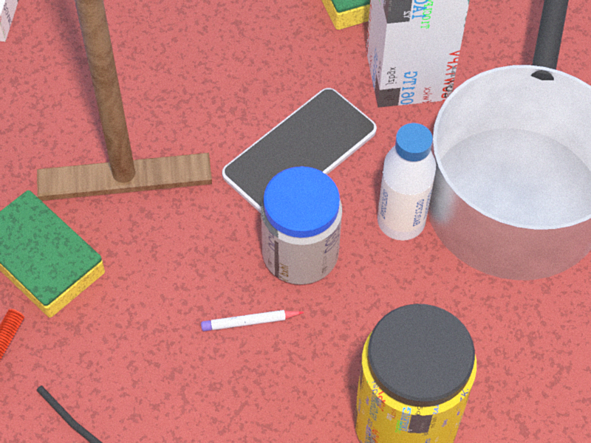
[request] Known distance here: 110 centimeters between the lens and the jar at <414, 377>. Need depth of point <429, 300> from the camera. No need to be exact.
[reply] 133 centimeters
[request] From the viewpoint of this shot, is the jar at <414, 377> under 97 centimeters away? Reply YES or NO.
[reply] NO
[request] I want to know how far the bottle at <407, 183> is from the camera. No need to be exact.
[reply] 127 centimeters
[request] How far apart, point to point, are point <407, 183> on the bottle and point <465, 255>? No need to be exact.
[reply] 12 centimeters
